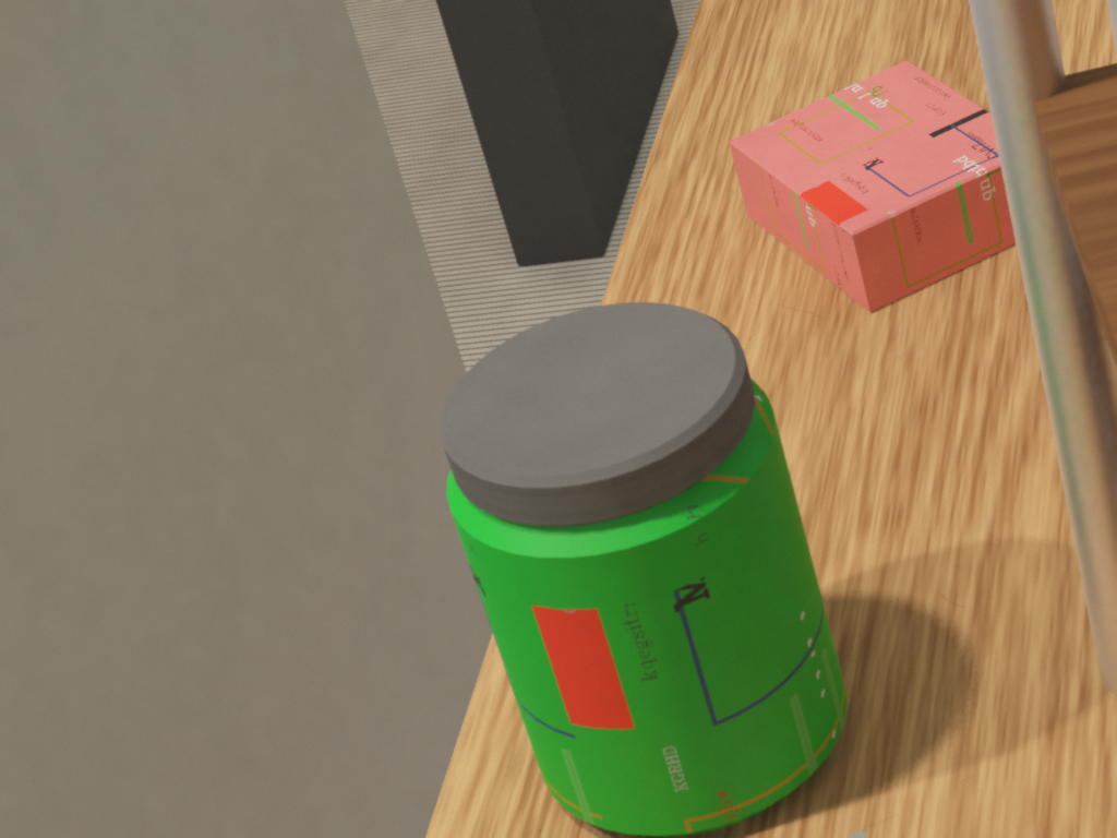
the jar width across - 8.1 cm
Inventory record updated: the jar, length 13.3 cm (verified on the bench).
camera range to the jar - 65.3 cm
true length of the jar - 13.3 cm
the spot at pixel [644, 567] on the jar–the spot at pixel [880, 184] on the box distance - 27.1 cm
